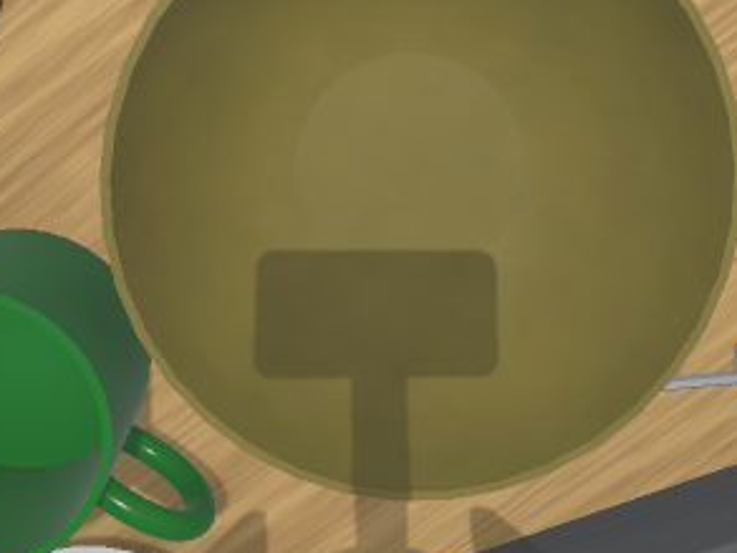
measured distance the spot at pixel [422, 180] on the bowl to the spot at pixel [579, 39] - 6.8 cm
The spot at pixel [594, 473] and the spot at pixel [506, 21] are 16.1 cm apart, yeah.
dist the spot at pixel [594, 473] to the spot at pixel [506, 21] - 16.1 cm
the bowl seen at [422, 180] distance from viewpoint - 44.8 cm
